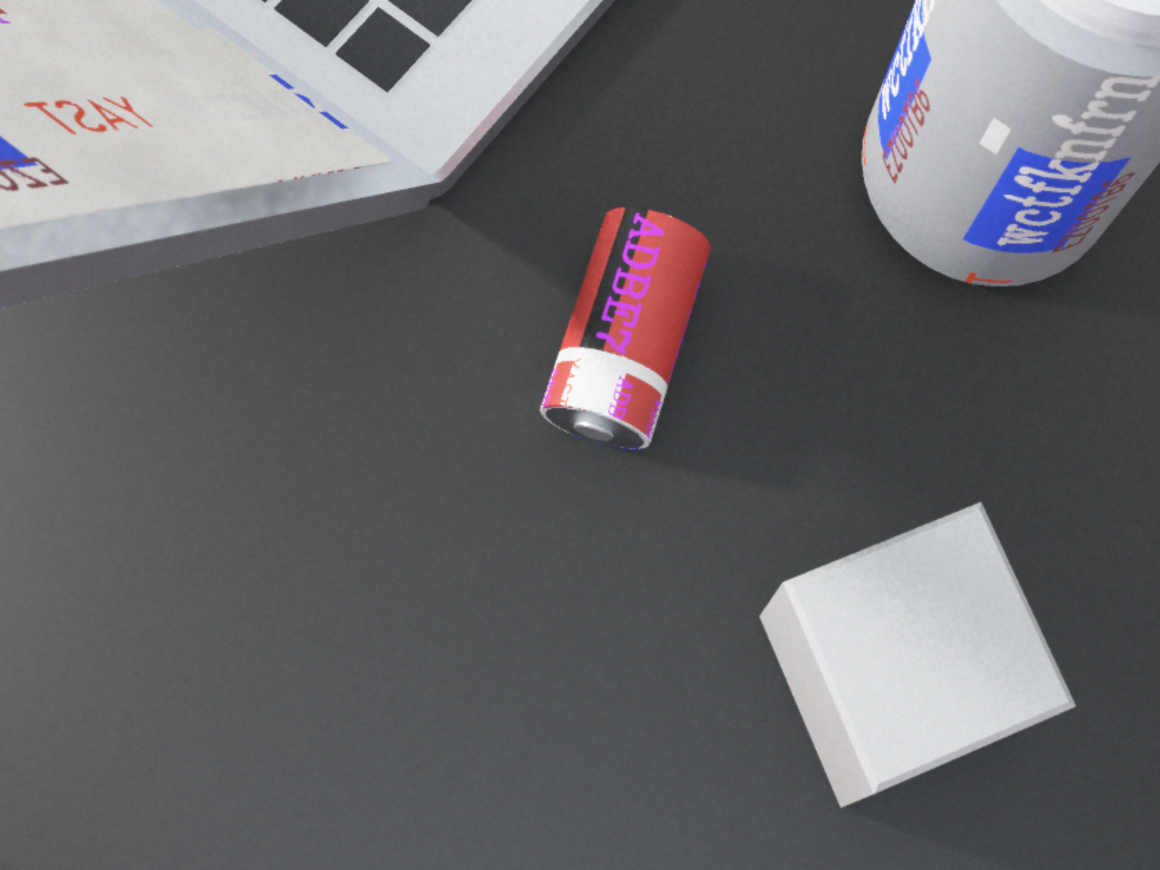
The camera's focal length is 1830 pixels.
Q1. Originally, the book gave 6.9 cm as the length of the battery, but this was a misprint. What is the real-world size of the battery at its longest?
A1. 5.4 cm

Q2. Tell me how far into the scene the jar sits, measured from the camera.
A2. 32.5 cm

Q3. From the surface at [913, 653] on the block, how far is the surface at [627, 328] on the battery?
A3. 9.6 cm

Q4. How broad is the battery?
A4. 2.5 cm

